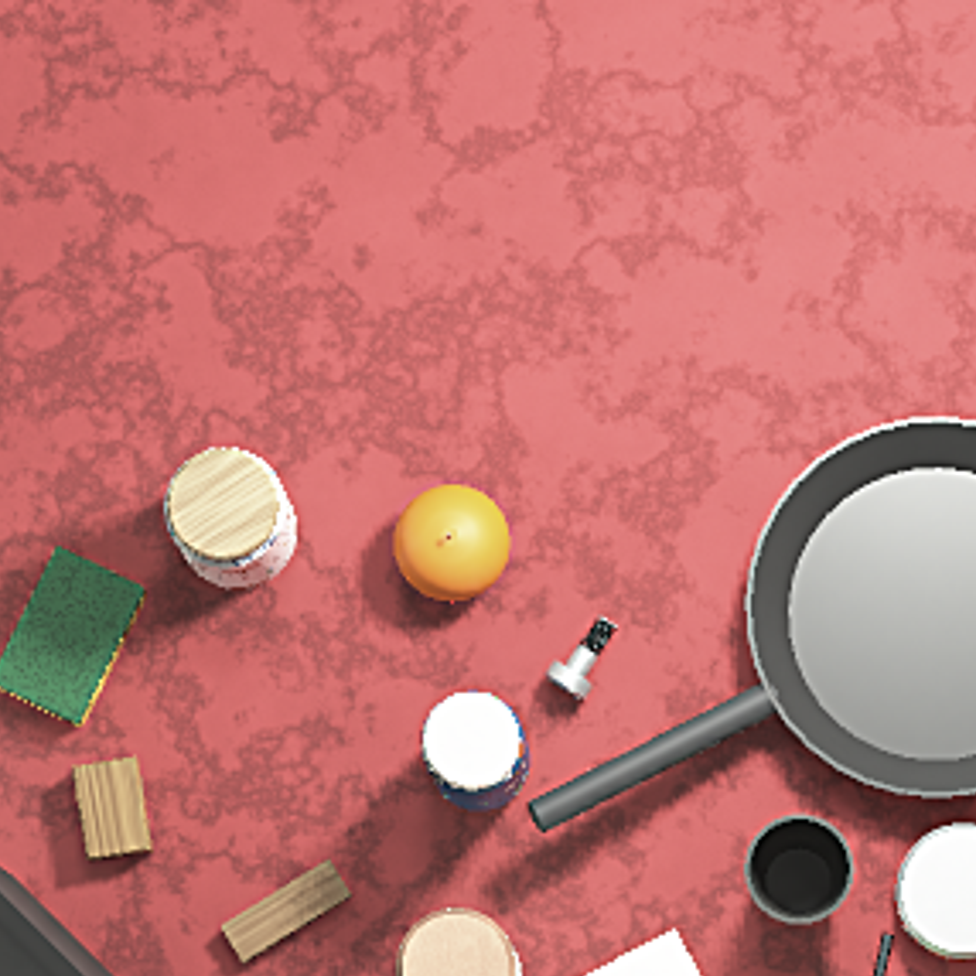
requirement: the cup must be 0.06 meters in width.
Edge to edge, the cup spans 0.07 meters.
